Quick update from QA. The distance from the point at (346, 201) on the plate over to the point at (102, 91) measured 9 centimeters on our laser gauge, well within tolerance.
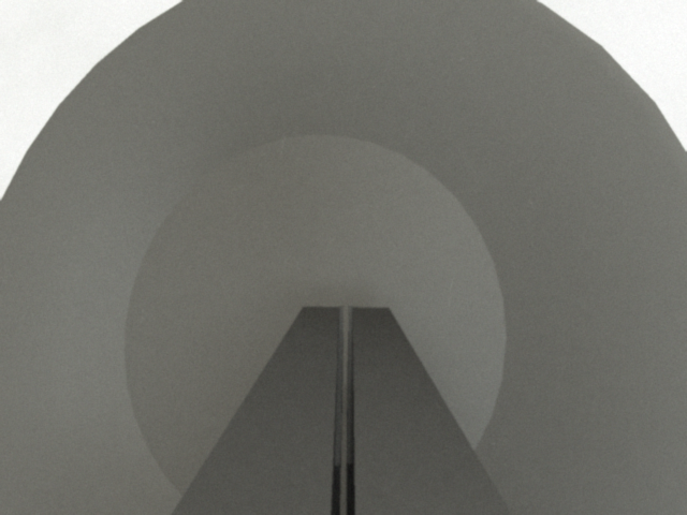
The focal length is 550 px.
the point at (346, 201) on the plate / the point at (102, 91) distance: 9 centimeters
